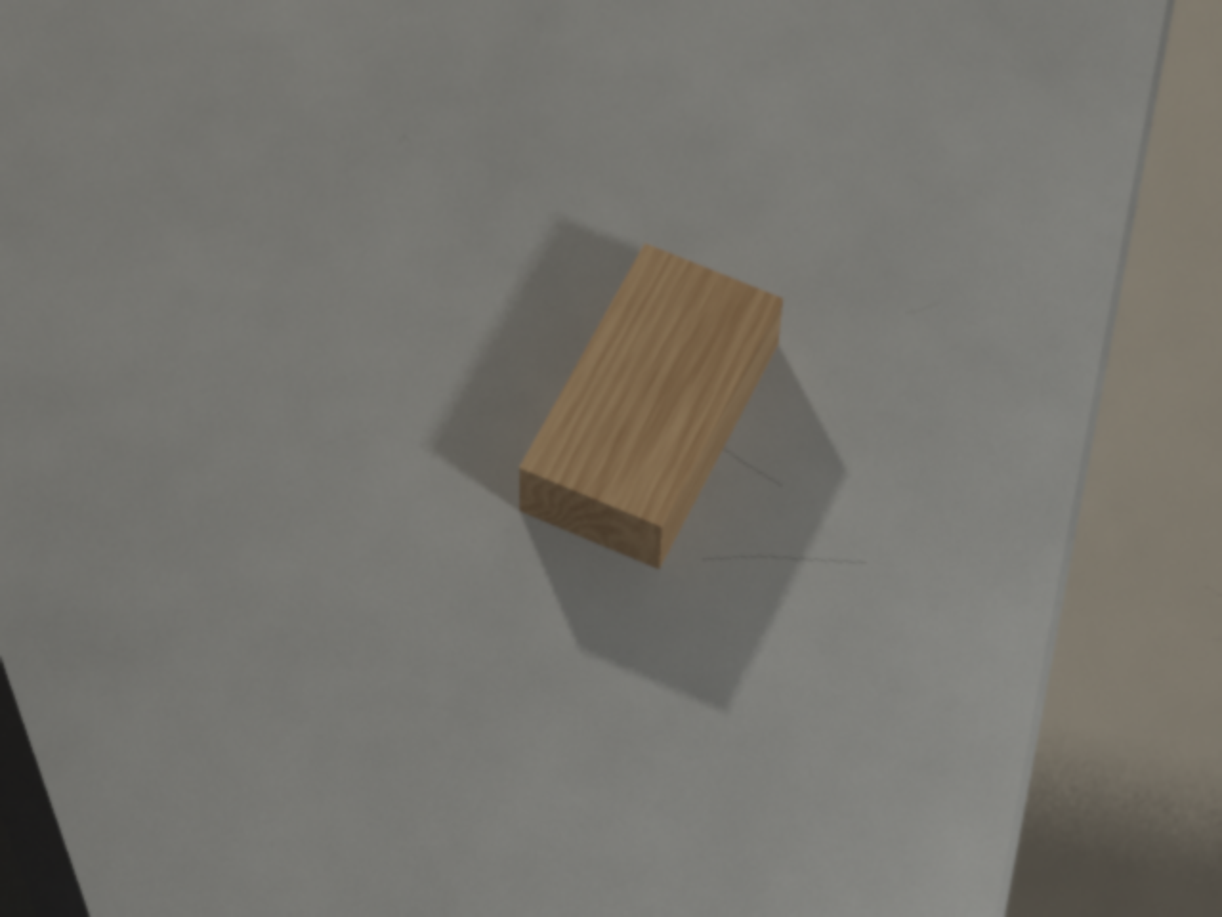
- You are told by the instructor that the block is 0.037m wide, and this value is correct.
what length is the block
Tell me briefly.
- The span of the block along its longest direction is 0.068m.
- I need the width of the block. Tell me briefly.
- The block measures 0.037m across.
